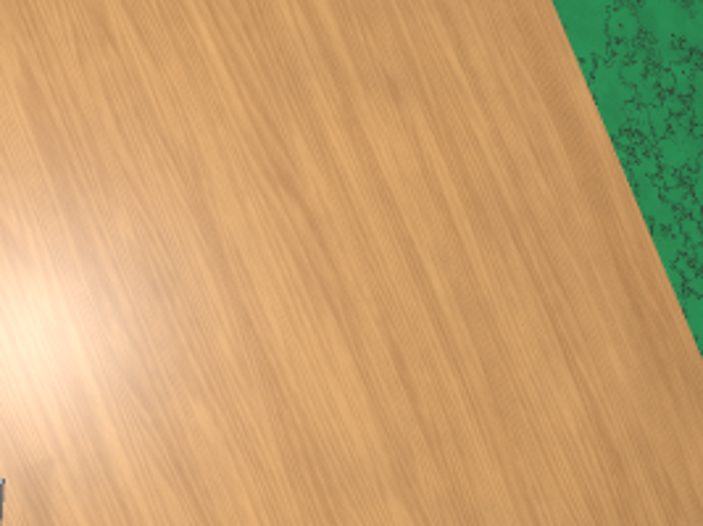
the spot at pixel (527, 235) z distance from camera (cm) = 48.1
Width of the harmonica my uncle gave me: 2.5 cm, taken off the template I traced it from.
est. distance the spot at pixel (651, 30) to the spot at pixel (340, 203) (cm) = 112.9
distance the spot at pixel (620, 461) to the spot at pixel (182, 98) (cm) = 34.2
